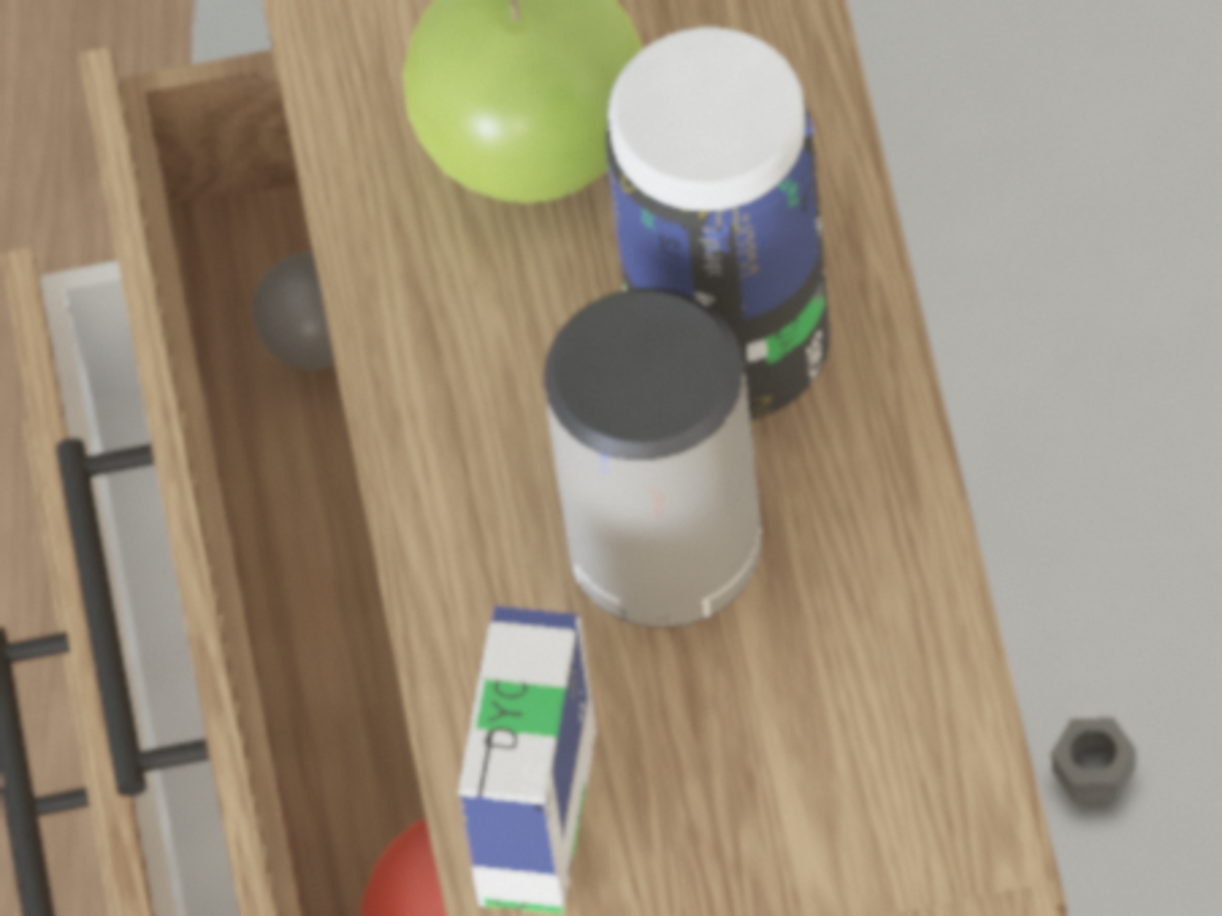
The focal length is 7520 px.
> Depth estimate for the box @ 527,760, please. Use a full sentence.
The camera sees the box @ 527,760 at a depth of 8 ft.
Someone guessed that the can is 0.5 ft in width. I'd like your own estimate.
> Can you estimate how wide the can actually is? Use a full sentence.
The true width of the can is 0.2 ft.
